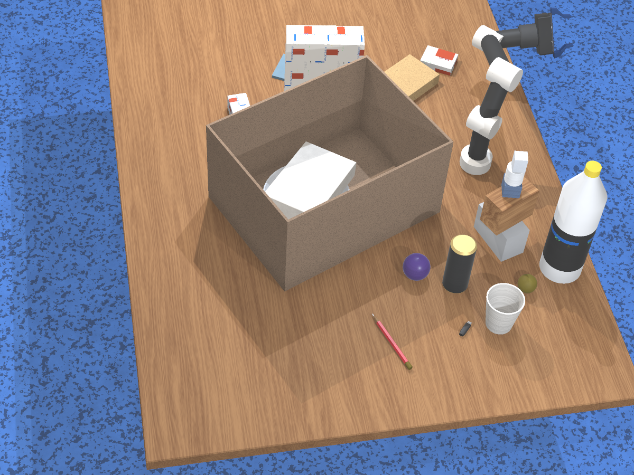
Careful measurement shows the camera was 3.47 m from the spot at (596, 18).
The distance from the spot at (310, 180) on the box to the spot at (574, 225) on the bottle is 0.46 m.
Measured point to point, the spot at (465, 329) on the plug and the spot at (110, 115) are 1.47 m apart.
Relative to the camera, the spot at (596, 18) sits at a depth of 3.47 m.
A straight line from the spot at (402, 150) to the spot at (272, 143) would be 0.23 m long.
